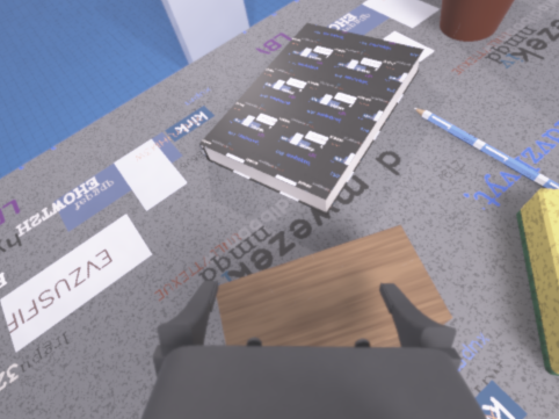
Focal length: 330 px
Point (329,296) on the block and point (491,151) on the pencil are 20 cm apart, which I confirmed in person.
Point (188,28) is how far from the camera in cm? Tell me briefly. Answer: 151.1 cm from the camera.
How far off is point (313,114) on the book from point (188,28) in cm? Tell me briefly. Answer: 147.4 cm
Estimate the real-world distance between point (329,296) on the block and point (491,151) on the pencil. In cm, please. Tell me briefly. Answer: Straight line: 20 cm.
